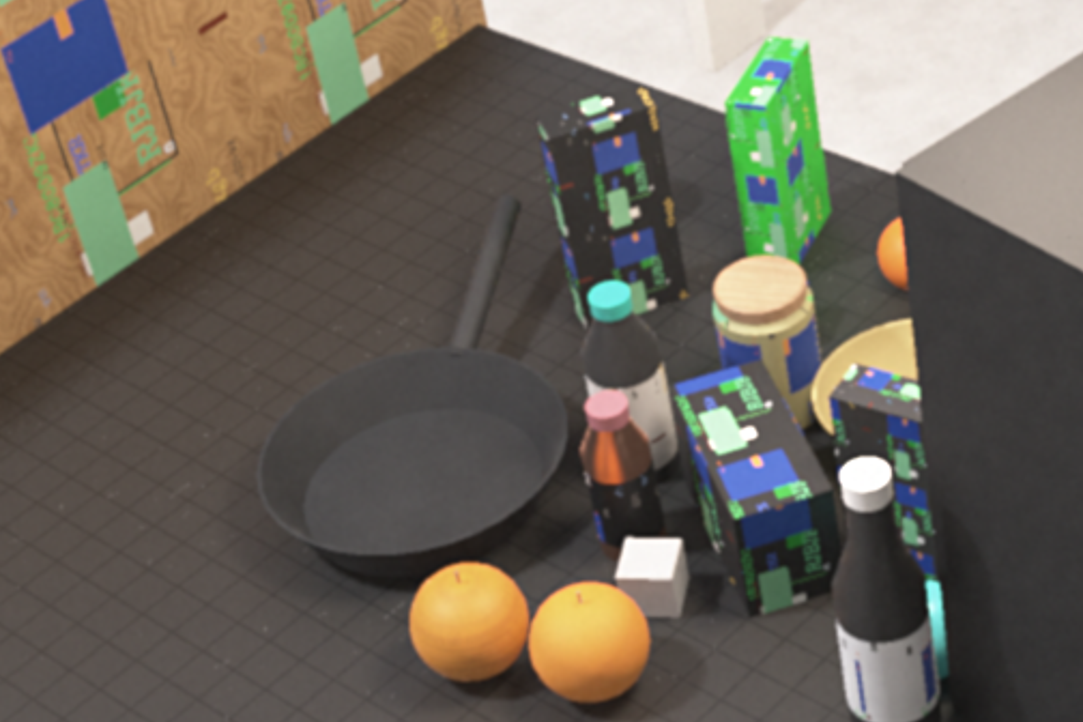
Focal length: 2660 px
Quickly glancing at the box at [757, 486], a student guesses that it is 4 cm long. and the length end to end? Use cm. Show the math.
Distance ≈ 190.4 cm
Edge pixels: (706, 376), (811, 596)
Apparent span = sqrt((811 - 706)^2 + (596 - 376)^2) = 244 px
Physical span = distance * apparent span / focal length = 190.4 * 244 / 2660 = 17.5 cm
